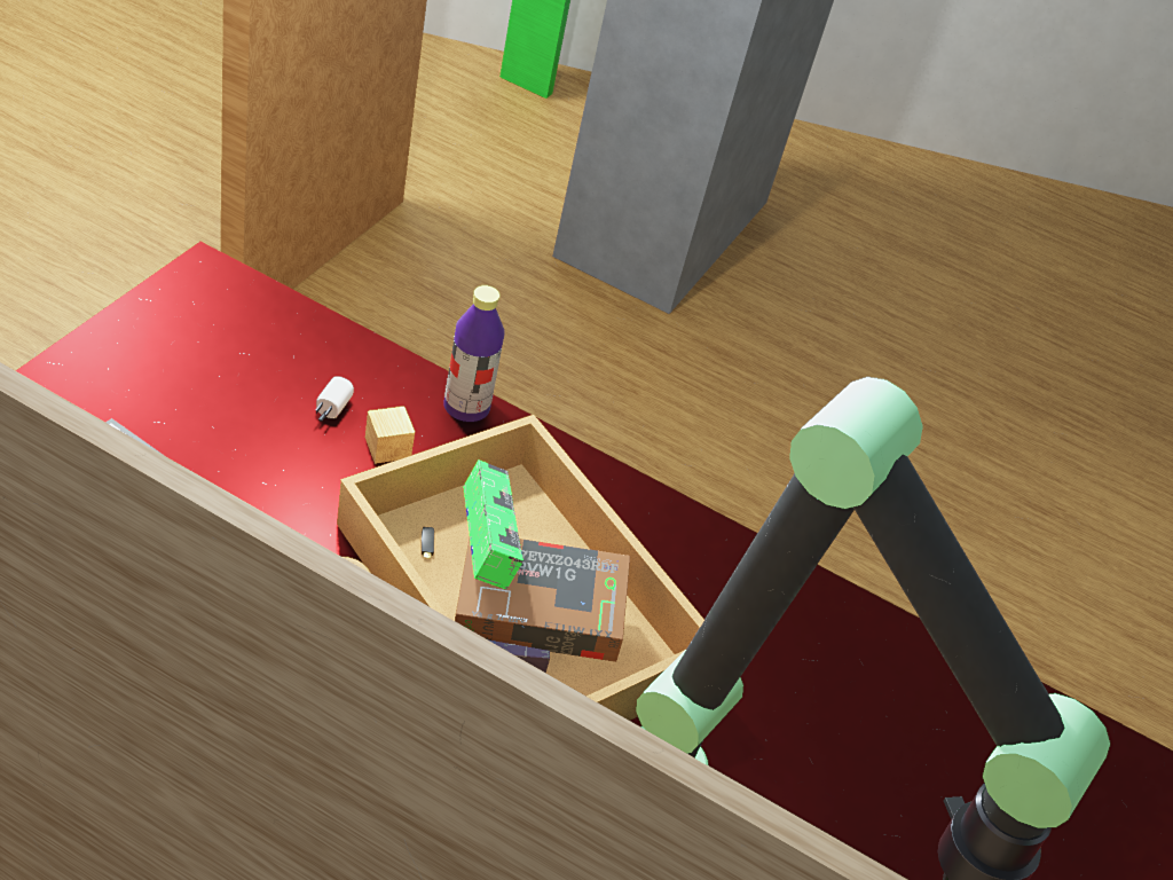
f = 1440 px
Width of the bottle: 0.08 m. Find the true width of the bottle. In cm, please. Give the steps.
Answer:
Real size ≈ 8.0 cm (your figure)
No estimate is needed, so the answer is 8.0 cm.
